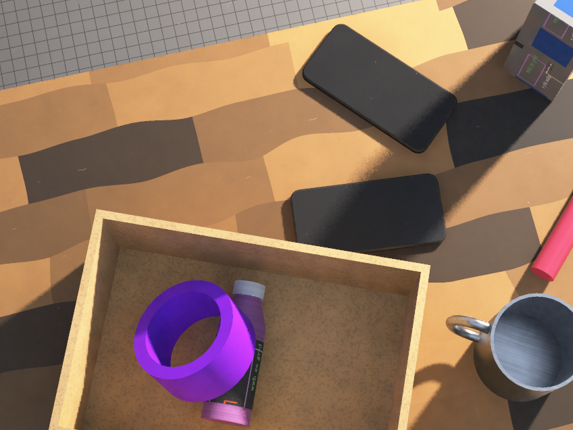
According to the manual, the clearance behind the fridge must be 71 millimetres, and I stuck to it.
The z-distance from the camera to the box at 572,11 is 1071 millimetres.
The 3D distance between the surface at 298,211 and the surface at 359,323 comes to 125 millimetres.
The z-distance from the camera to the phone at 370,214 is 1182 millimetres.
